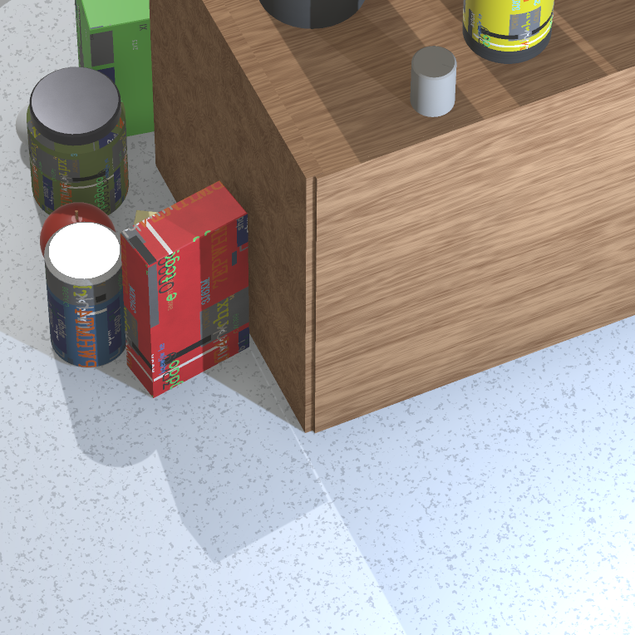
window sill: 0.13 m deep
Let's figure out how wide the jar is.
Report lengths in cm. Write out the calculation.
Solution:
Depth ≈ 356.7 cm
Opposite edges: (28, 144), (125, 139)
Apparent span = √((125 − 28)² + (144 − 139)²) = 97 px
Focal length ≈ 4230 px
Real span = depth × apparent span ÷ focal length = 356.7 × 97 ÷ 4230 = 8.2 cm
